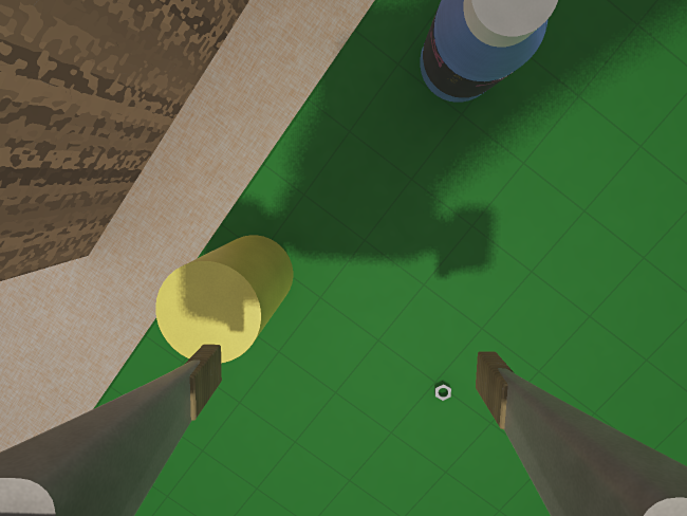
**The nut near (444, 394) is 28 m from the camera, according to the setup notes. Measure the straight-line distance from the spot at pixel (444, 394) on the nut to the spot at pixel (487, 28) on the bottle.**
21.1 cm

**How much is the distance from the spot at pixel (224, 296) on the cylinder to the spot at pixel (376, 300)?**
10.8 cm

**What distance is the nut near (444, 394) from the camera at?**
That 28 m doesn't fit this picture. I'd estimate 27.8 cm.

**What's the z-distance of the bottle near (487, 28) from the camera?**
15 cm

